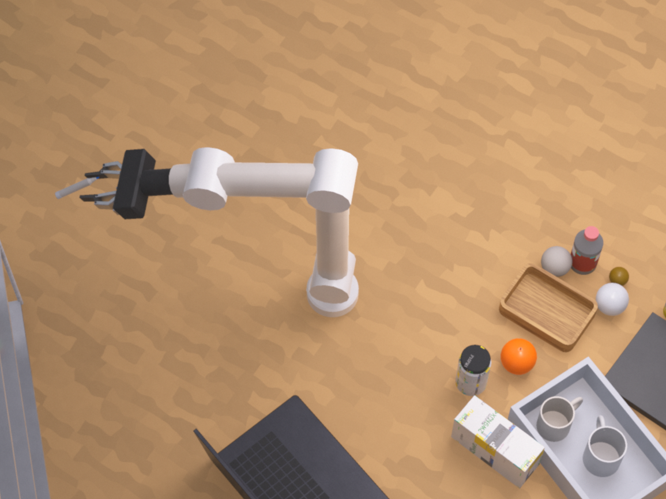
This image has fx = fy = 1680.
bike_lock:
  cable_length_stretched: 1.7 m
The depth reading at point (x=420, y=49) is 3.9 m.
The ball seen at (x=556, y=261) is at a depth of 3.58 m.
